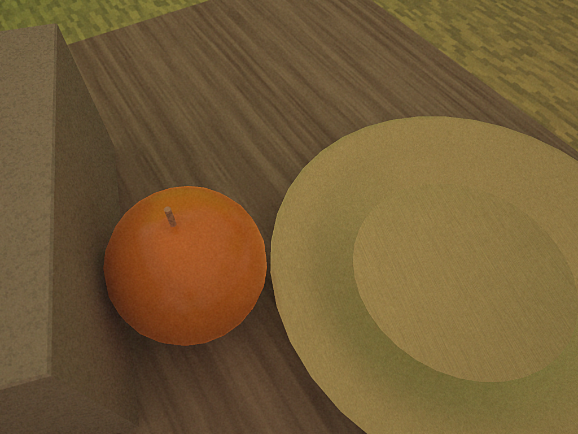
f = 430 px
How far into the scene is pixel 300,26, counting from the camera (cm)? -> 35.5 centimeters
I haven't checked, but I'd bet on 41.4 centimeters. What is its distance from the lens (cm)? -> 35.5 centimeters
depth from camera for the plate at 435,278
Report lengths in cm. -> 22.1 centimeters
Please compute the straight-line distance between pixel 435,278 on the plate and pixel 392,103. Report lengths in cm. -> 13.8 centimeters
